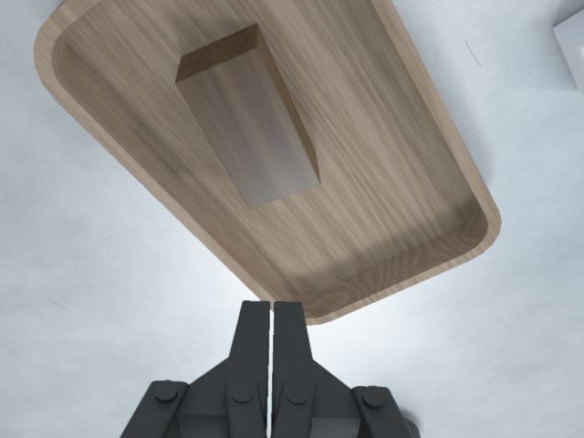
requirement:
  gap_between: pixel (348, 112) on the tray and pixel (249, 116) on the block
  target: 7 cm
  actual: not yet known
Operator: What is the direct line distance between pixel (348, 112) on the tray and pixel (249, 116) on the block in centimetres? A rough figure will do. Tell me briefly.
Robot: Just about 5 cm.
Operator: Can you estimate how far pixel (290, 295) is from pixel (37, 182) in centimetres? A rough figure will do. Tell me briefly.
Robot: 14 cm or so.
